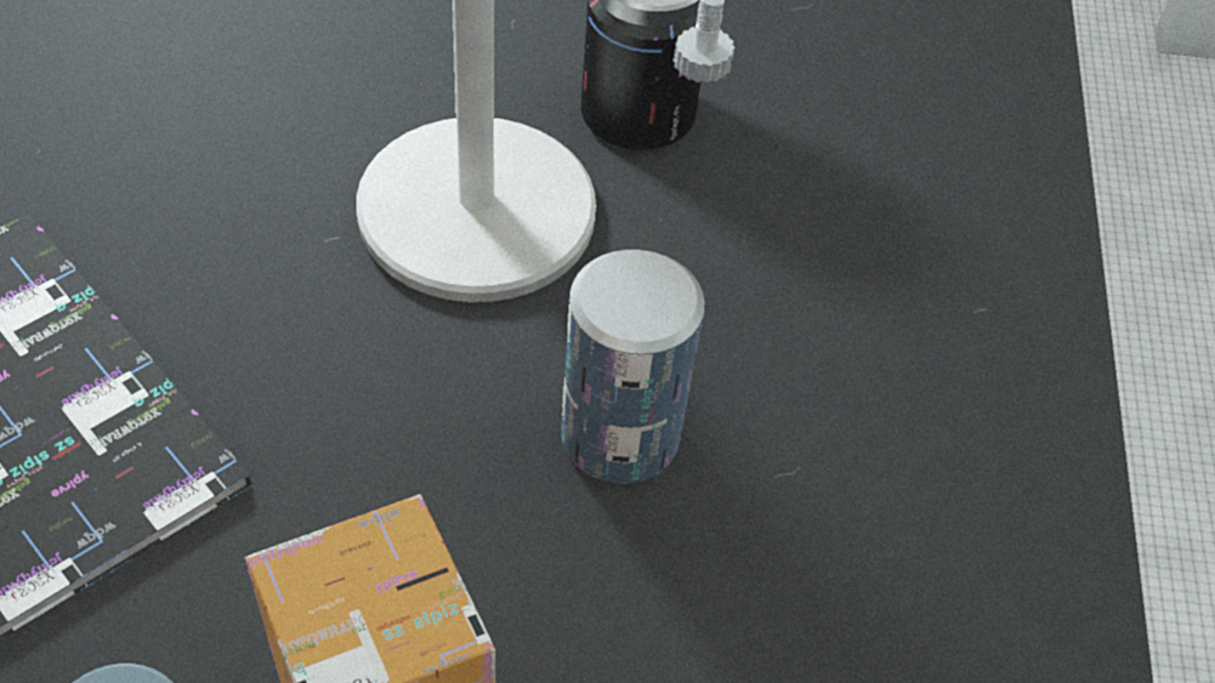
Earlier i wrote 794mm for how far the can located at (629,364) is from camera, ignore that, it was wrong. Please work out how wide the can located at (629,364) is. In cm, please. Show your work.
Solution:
Distance ≈ 72.6 cm
Edge pixels: (566, 362), (692, 371)
Size in the image = sqrt((692 - 566)^2 + (371 - 362)^2) = 126 px
Focal length ≈ 1450 px
Physical size = distance * size in the image / focal length = 72.6 * 126 / 1450 = 6.3 cm
